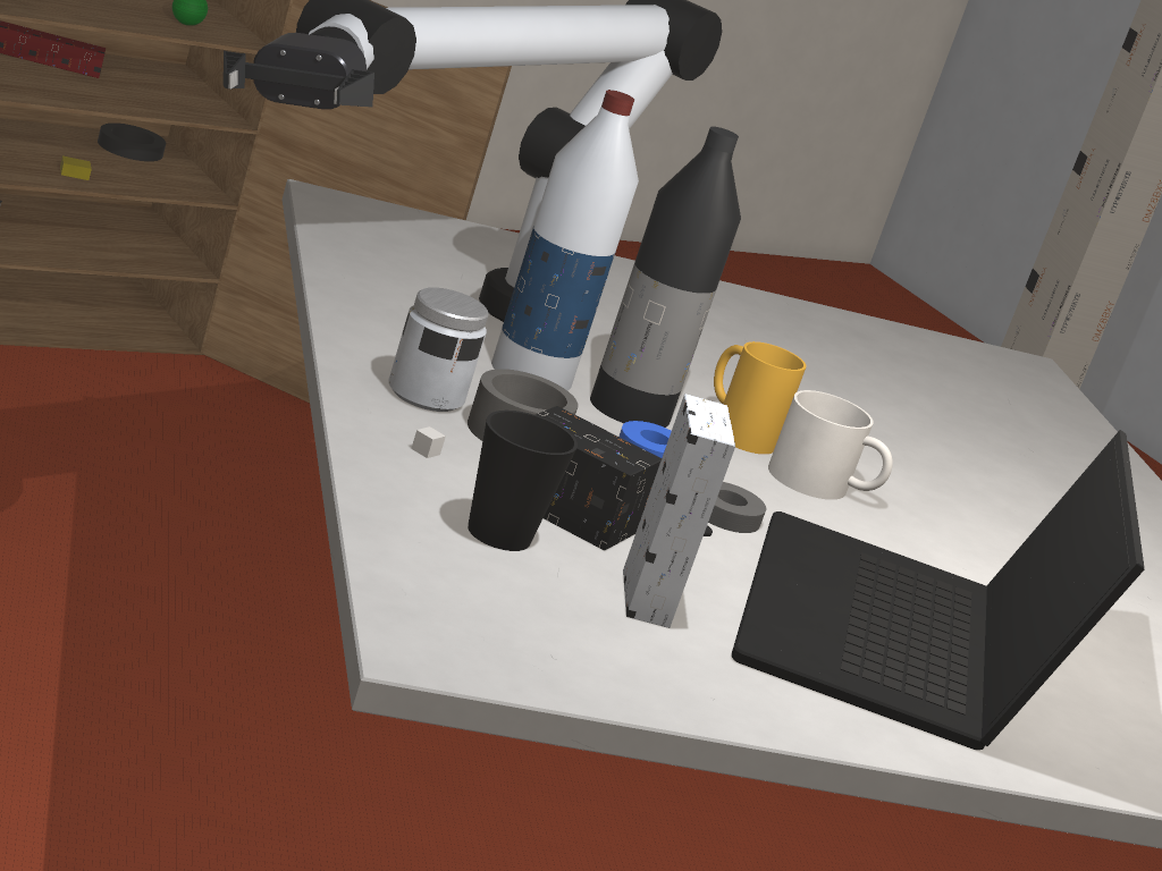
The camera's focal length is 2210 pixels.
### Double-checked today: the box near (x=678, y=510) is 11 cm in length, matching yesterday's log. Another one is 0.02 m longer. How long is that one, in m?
0.13 m.

